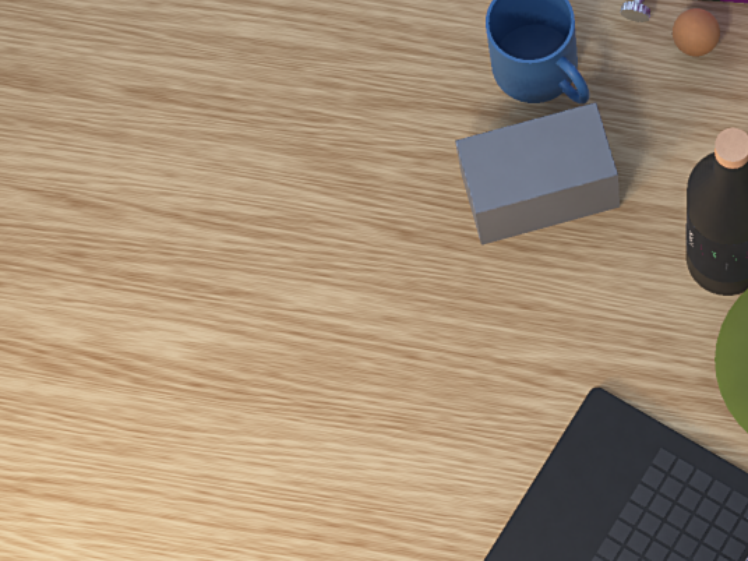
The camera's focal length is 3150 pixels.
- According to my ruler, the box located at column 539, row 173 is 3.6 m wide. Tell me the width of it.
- Roughly 0.13 m. The 3.6 m figure must have the wrong number or unit.
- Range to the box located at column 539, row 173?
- Roughly 2.84 m.
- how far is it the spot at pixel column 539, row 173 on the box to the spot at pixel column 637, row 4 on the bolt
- Roughly 0.22 m.
